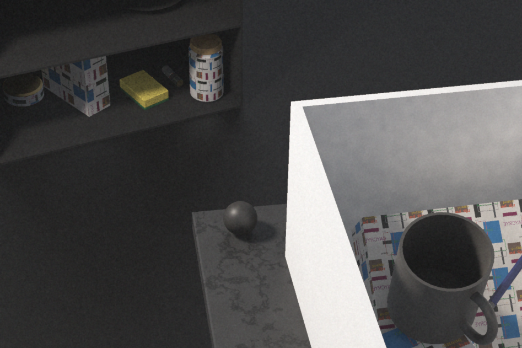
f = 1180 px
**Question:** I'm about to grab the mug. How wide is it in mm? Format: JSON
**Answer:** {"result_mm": 92}

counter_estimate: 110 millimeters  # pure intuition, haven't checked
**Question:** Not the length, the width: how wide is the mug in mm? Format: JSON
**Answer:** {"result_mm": 92}

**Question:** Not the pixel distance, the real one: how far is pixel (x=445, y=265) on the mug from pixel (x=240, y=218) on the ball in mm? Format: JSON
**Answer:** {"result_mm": 284}

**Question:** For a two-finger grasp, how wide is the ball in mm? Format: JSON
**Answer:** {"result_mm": 39}

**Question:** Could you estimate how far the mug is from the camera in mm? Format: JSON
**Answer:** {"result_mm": 1179}

